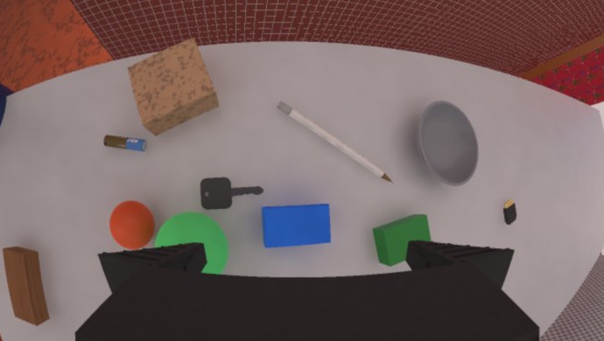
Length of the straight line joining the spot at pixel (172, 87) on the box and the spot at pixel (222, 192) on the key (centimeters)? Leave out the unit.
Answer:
9.7
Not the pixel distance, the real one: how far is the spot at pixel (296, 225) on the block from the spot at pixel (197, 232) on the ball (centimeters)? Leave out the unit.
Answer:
7.6
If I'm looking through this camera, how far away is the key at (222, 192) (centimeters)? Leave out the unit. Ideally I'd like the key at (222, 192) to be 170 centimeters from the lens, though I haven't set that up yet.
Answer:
20.8
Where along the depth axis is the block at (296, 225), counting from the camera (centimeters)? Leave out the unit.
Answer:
19.6
